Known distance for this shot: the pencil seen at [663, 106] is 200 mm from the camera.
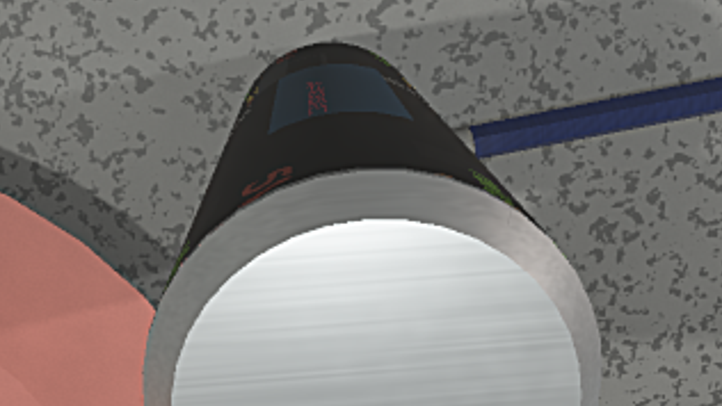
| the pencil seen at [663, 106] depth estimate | 200 mm |
